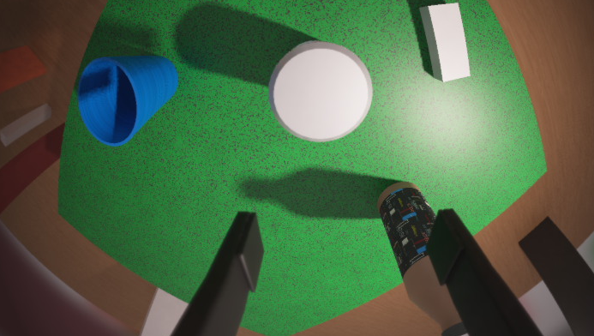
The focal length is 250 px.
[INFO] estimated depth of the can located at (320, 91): 5.6 inches
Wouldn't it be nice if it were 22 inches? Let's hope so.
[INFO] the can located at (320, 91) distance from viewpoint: 5.6 inches
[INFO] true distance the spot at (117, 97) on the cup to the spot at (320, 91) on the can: 9.2 inches
